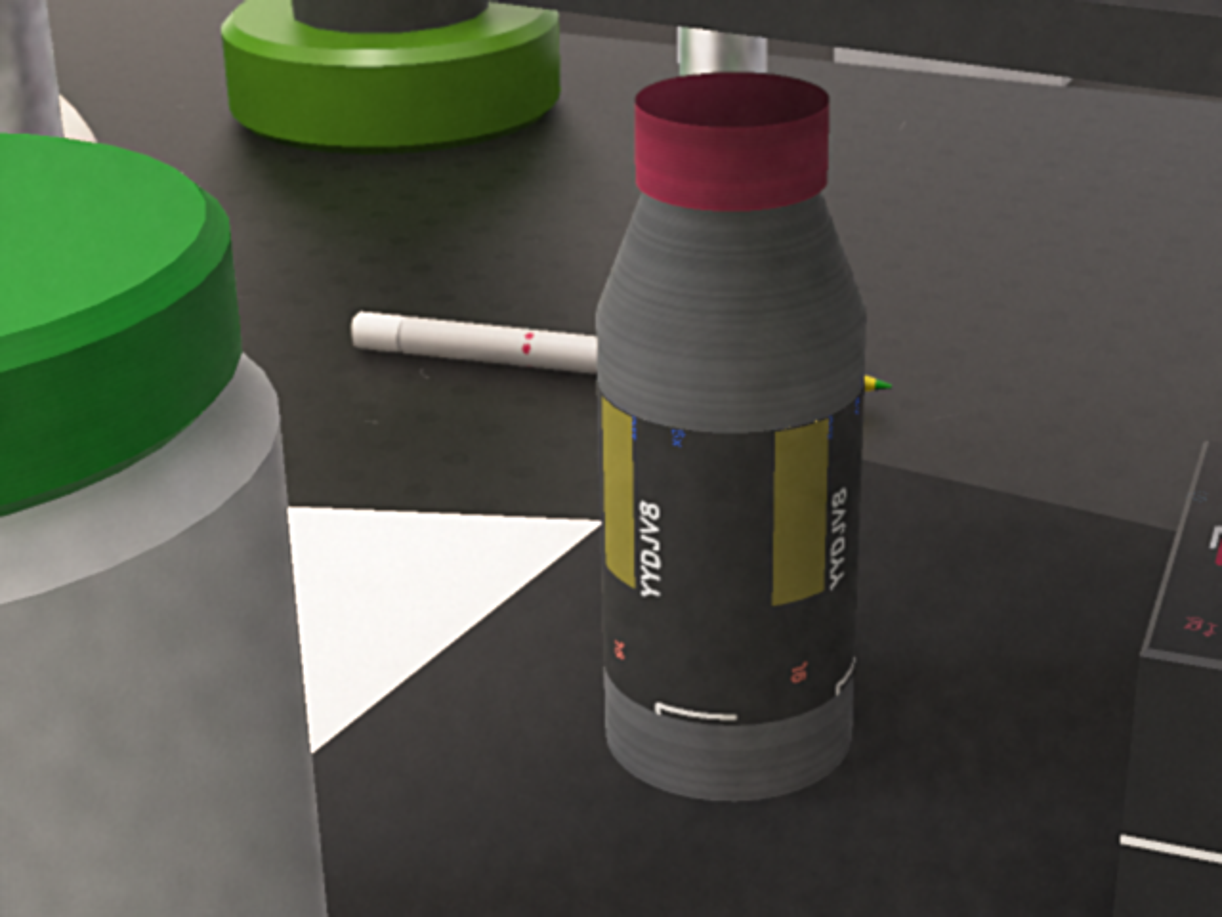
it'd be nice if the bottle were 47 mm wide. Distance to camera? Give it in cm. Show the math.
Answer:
Physical span: about 4.2 cm
Edges: (598, 435), (862, 435)
Apparent span = 862 - 598 = 264 px
Focal length: about 2140 px
Depth = focal length * physical span / apparent span = 2140 * 4.2 / 264 = 34.0 cm
